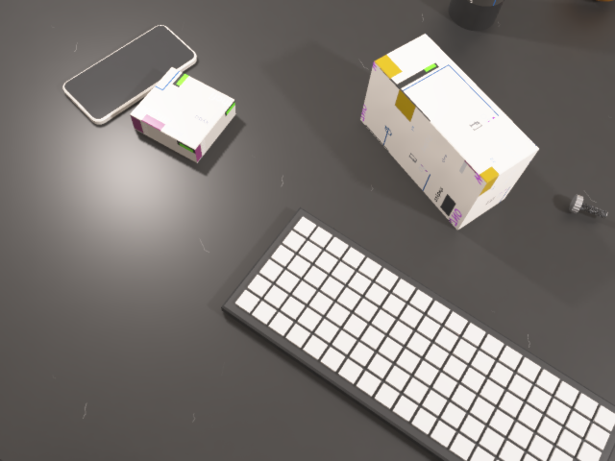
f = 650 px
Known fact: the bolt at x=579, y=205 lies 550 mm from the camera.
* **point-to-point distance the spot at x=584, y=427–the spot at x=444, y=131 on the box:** 240 mm
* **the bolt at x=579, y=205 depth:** 550 mm
